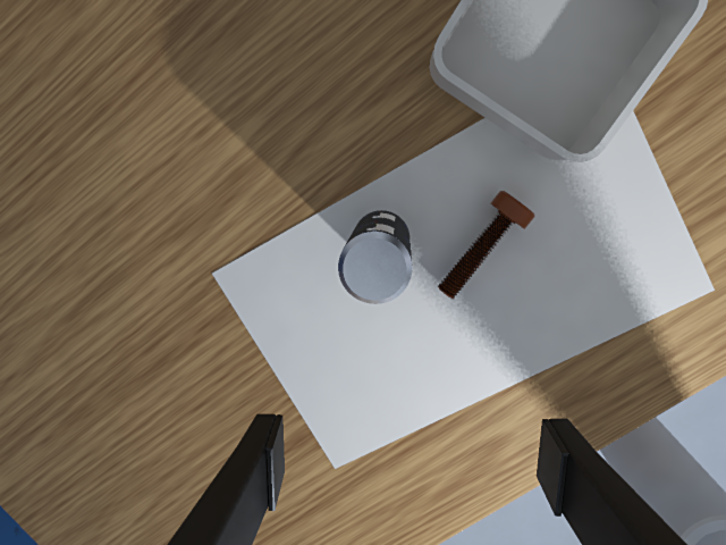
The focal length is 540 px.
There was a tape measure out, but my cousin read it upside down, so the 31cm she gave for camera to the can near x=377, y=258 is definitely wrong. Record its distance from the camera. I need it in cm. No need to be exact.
38

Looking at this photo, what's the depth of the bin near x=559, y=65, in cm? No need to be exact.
46

